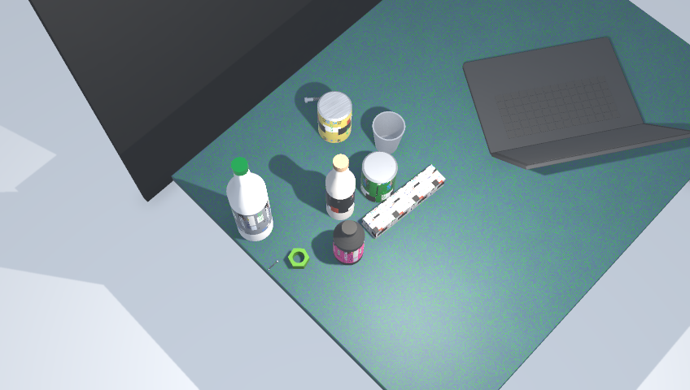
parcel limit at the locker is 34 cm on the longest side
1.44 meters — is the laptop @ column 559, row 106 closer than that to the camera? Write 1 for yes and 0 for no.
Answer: 0
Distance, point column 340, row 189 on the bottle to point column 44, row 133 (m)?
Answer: About 1.3 meters
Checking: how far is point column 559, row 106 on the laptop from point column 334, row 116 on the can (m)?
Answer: About 0.53 meters
